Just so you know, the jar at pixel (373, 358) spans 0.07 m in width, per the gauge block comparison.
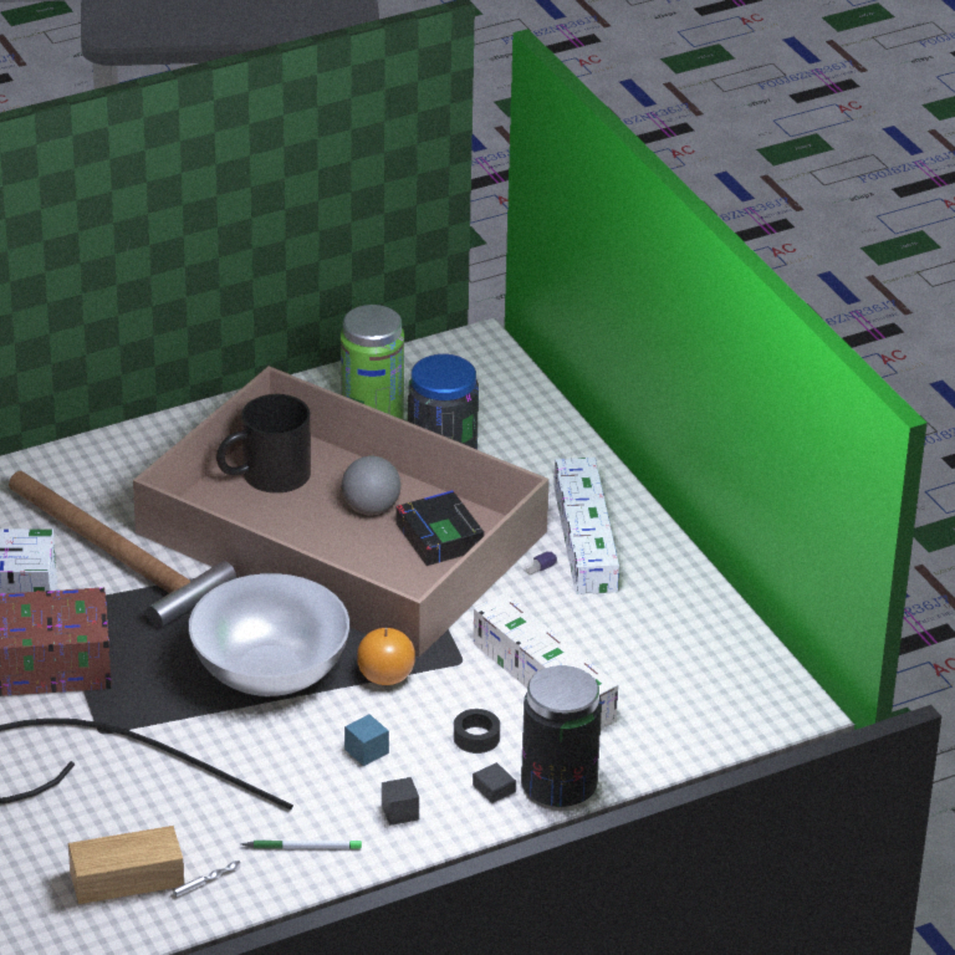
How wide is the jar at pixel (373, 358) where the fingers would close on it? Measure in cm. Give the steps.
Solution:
True size = 7.0 cm (as stated)
No estimate is needed, so the answer is 7.0 cm.
